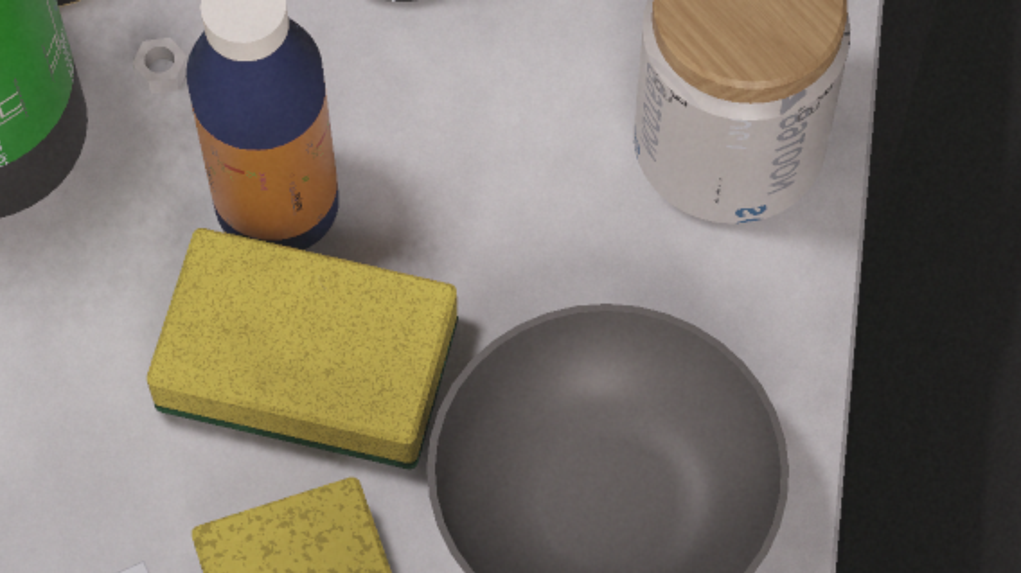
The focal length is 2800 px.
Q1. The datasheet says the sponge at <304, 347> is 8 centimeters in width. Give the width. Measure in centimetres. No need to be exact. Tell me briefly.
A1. The width across the sponge at <304, 347> works out to 8 centimeters.

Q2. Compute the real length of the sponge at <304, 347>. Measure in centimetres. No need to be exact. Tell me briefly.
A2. The span of the sponge at <304, 347> along its longest direction is 12 centimeters.

